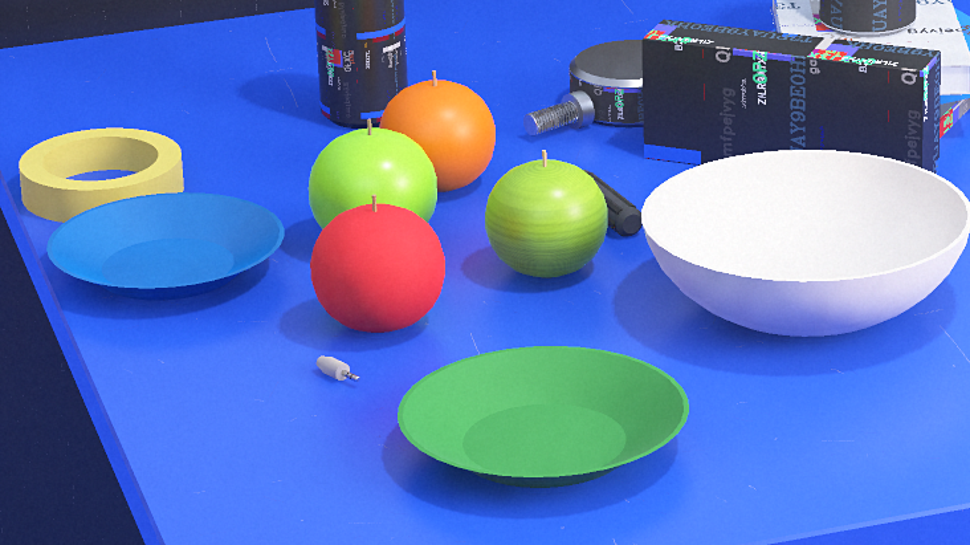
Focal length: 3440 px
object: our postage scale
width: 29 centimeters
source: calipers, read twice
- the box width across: 7 centimeters
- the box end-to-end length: 20 centimeters
